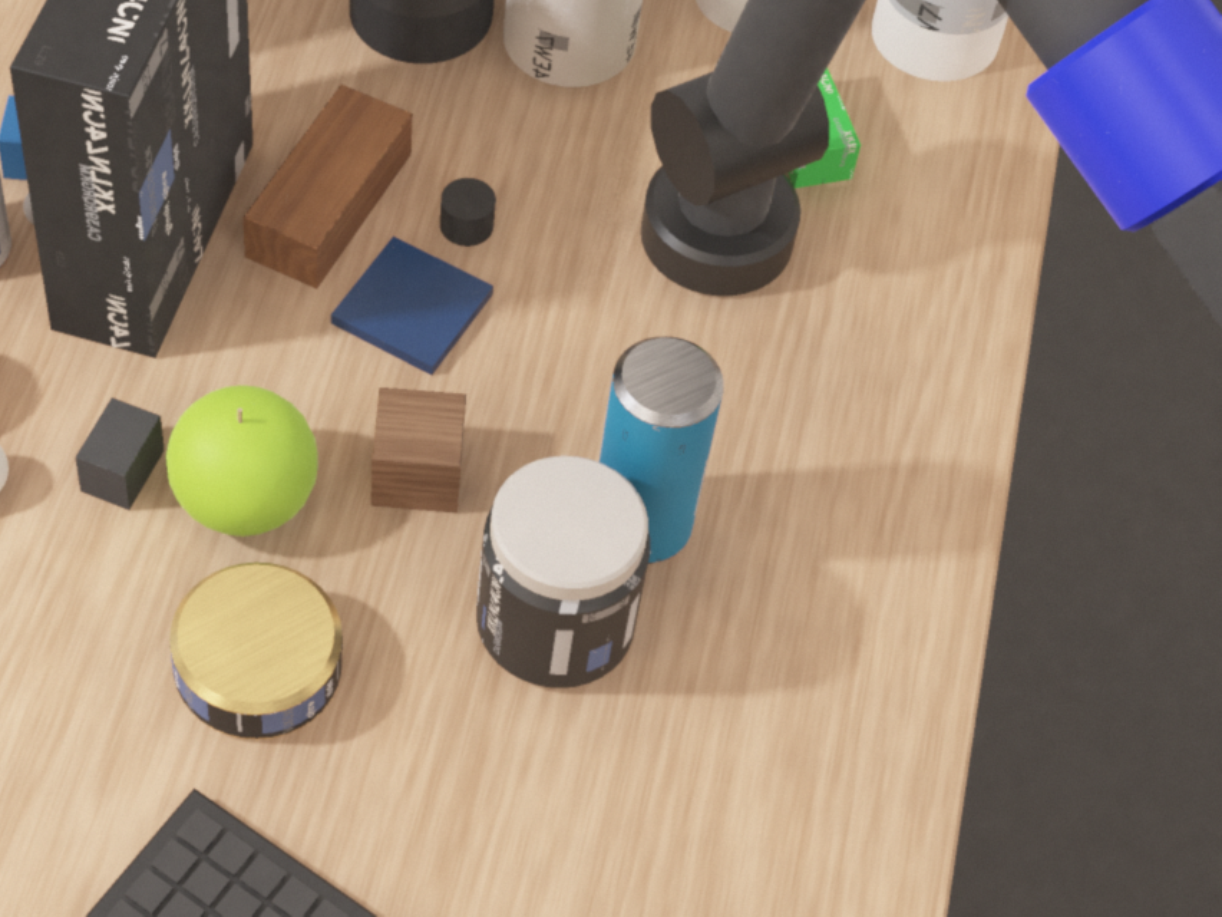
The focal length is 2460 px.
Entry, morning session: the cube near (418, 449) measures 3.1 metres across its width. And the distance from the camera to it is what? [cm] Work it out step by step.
3.1 metres can't be right, so I'll go by the picture.
Actual size ≈ 4.5 cm
Edge pixels: (373, 446), (461, 453)
Size in the image = sqrt((461 - 373)^2 + (453 - 446)^2) = 88 px
Distance from the camera = focal length * actual size / size in the image = 2460 * 4.5 / 88 = 125.8 cm
